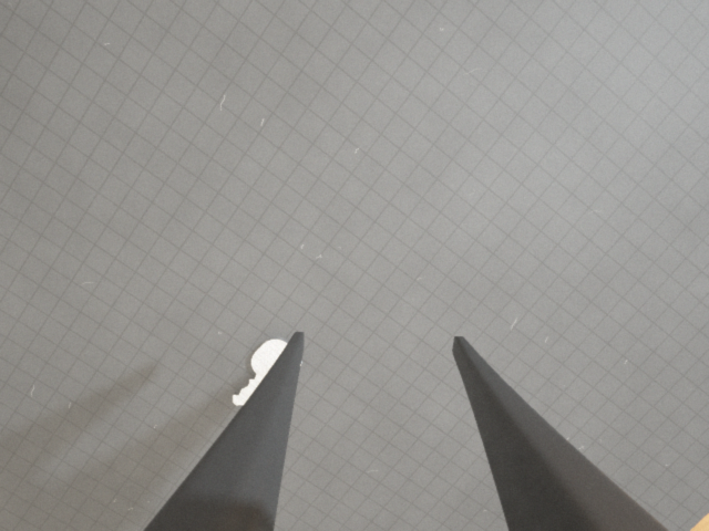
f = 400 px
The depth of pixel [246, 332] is 183 millimetres.
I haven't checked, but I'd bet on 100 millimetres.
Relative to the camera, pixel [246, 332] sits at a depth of 183 millimetres.
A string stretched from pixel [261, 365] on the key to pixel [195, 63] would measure 132 millimetres.
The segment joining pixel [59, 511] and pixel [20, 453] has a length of 36 millimetres.
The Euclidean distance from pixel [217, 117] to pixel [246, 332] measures 95 millimetres.
